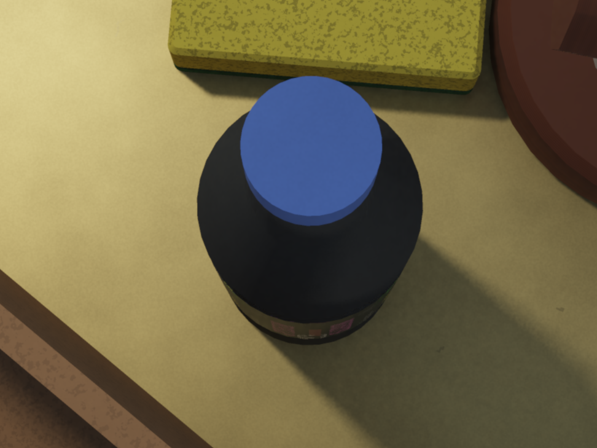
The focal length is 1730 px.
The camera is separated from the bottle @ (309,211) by 14.3 inches.
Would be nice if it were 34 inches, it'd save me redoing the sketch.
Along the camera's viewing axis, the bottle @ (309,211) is 14.3 inches out.
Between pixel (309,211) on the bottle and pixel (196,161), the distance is 9.4 inches.
